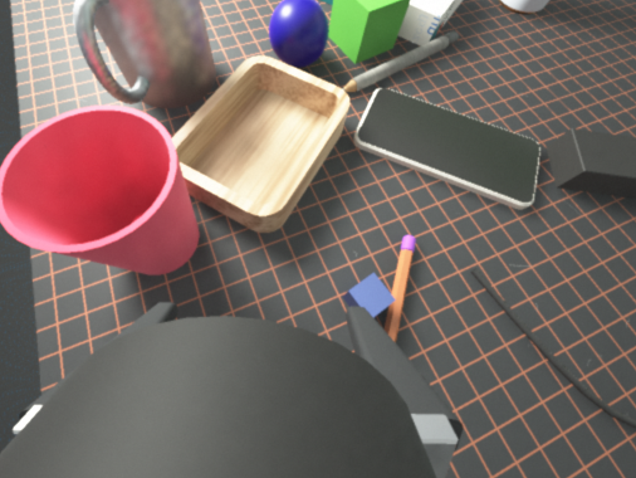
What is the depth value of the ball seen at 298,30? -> approximately 9 in
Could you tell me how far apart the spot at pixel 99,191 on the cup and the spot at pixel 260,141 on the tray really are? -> approximately 4.9 in
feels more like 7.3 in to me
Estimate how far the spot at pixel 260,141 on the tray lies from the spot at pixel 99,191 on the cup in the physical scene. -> approximately 4.9 in
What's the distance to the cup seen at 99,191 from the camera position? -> approximately 6.4 in
